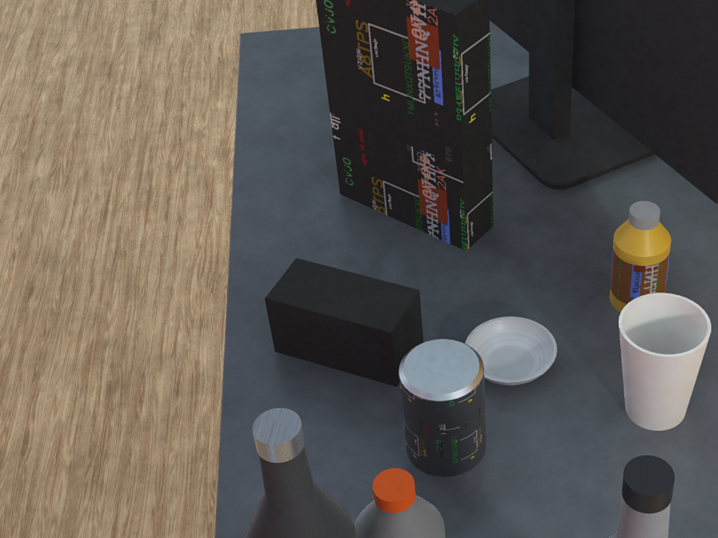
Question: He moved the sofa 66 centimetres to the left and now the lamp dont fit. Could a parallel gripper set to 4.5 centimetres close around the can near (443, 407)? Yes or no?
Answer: No.

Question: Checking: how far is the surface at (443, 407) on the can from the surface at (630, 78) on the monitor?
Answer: 47.9 centimetres.

